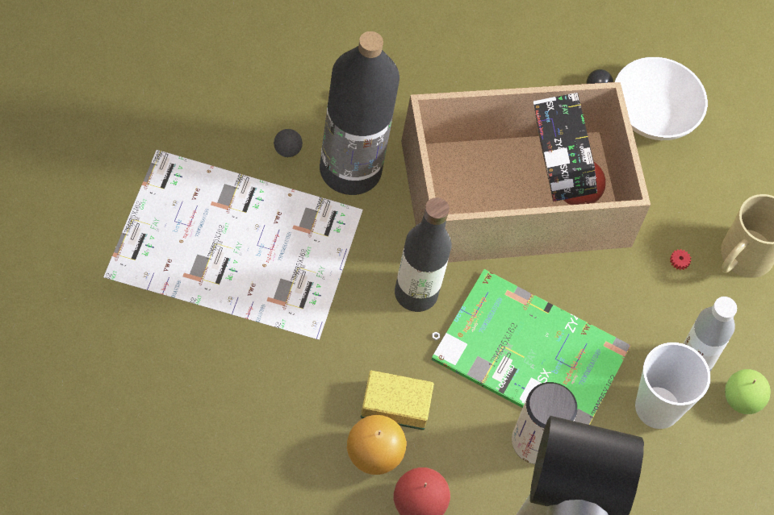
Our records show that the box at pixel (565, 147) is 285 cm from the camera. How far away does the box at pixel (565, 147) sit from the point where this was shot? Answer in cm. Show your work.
Depth ≈ 285.0 cm (given)
So the depth is 285.0 cm.
